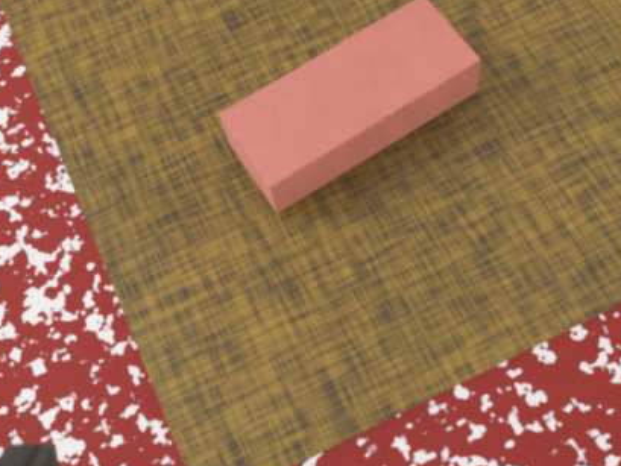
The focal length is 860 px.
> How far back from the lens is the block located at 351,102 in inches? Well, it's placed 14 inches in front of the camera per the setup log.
The depth is 14 inches.
